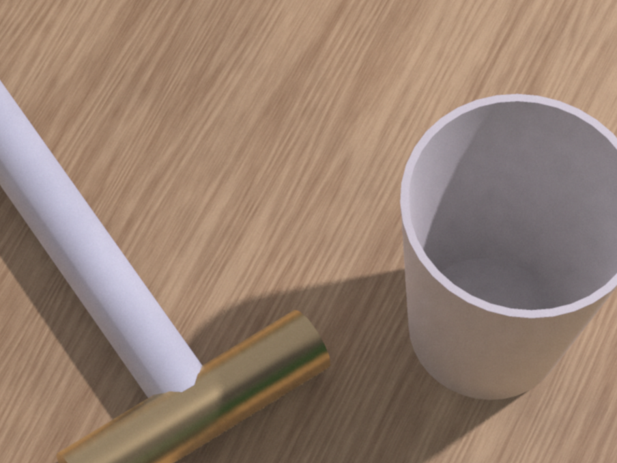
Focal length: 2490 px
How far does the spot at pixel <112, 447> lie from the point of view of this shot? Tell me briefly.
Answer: The depth is 948 mm.
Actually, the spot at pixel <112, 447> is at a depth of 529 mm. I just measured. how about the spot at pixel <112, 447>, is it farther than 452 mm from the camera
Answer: Yes
